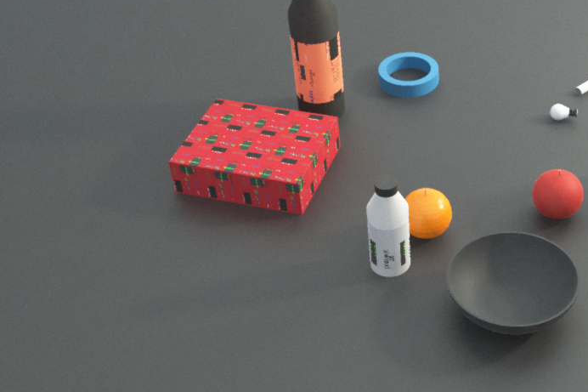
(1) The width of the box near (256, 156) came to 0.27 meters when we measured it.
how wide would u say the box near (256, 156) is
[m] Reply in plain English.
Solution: The span of the box near (256, 156) from edge to edge is 0.27 meters.
